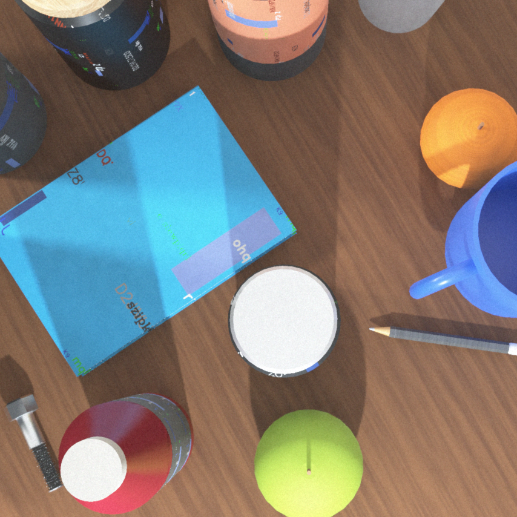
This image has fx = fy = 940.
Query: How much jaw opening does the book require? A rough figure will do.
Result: about 0.12 m
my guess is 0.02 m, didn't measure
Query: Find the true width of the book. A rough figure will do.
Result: about 0.12 m
